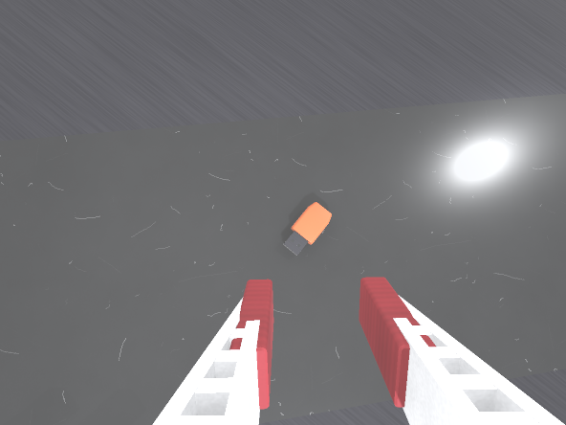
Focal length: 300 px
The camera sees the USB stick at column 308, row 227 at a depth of 203 millimetres.
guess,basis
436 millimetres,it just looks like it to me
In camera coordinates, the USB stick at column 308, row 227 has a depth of 203 millimetres.
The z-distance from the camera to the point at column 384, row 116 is 235 millimetres.
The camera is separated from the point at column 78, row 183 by 205 millimetres.
